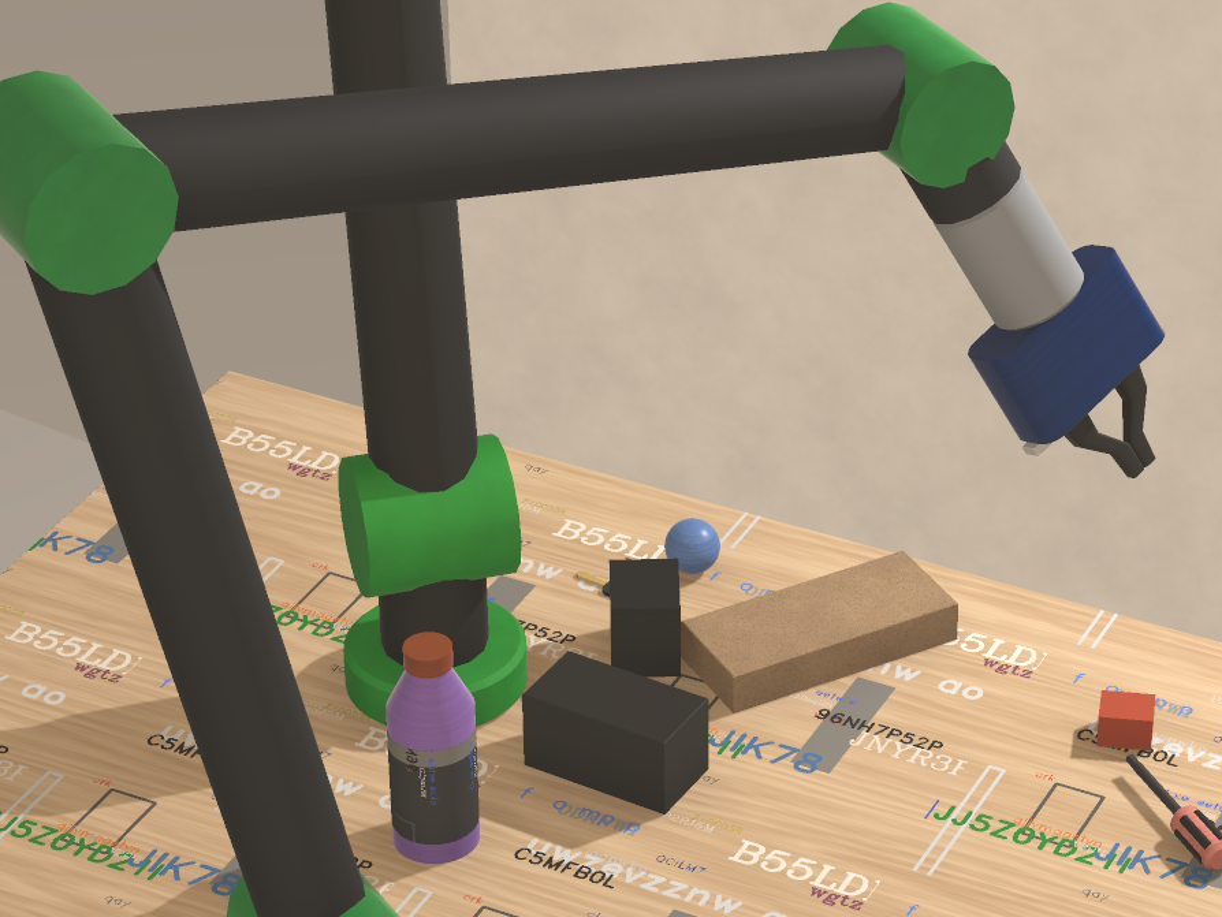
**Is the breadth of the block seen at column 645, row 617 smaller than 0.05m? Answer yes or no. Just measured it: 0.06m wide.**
no

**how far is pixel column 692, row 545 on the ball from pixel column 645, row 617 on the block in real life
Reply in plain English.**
A straight line from pixel column 645, row 617 on the block to pixel column 692, row 545 on the ball would be 0.15m long.

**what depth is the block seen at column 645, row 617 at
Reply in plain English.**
Relative to the camera, the block seen at column 645, row 617 sits at a depth of 3.7m.

